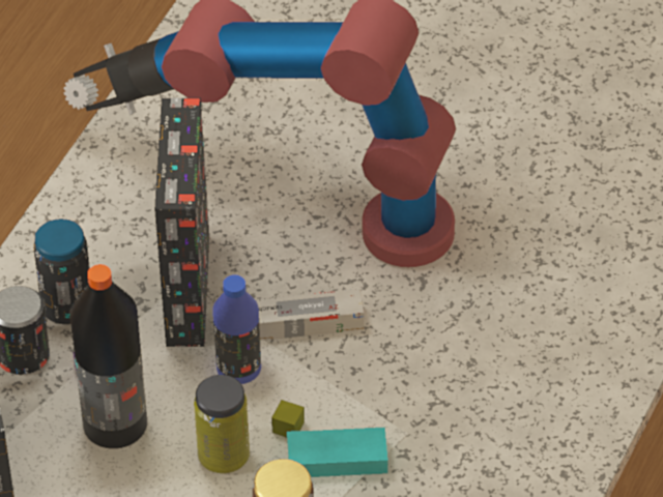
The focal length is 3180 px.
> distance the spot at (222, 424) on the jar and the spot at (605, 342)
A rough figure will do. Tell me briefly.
Approximately 2 ft.
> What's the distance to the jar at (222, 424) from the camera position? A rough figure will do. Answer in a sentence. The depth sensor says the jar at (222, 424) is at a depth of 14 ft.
It's 14 ft away.
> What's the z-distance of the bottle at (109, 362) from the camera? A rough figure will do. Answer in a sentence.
That's 14 ft.
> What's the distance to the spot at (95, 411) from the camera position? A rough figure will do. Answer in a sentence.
The camera is 14 ft from the spot at (95, 411).
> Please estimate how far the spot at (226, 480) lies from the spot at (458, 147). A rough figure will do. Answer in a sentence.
I get 2 ft.
